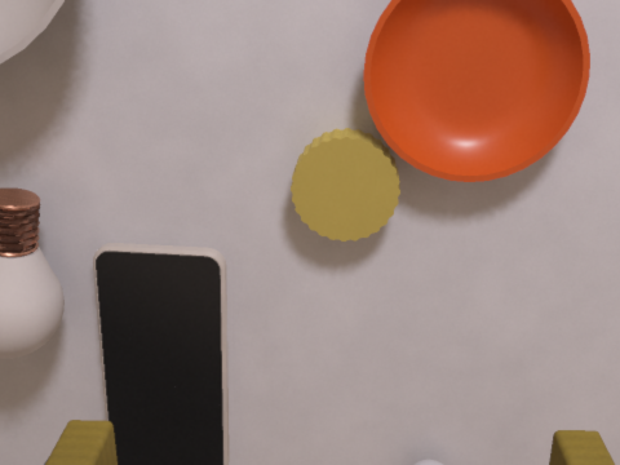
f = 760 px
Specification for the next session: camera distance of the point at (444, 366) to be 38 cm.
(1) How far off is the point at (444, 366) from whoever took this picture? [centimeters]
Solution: 40.9 centimeters.
